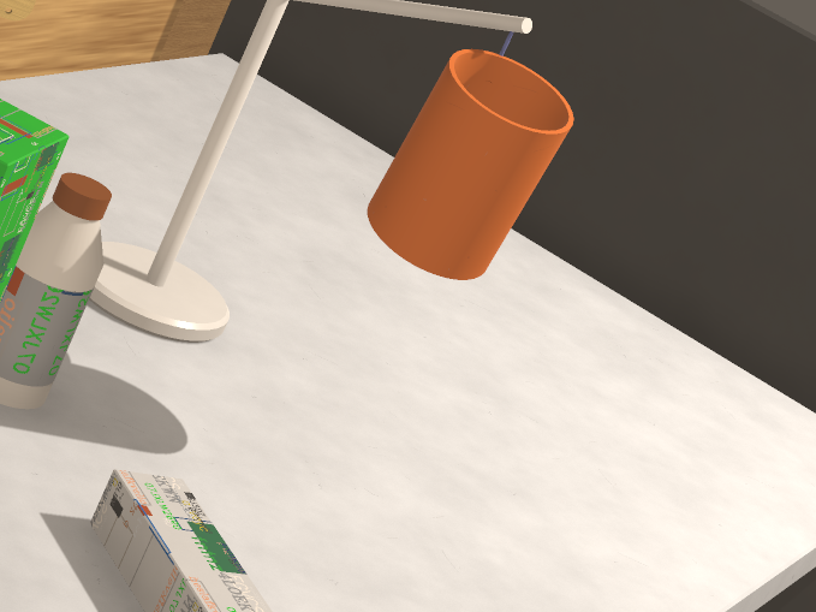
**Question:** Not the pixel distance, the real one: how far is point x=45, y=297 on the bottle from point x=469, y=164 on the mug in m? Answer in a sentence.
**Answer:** The Euclidean distance from point x=45, y=297 on the bottle to point x=469, y=164 on the mug measures 0.24 m.

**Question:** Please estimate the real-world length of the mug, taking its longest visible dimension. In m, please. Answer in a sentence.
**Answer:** The span of the mug along its longest direction is 0.13 m.

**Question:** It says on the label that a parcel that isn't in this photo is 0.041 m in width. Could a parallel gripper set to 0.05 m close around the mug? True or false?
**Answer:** False.

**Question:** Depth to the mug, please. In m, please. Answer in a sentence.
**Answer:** The depth of the mug is 1.46 m.

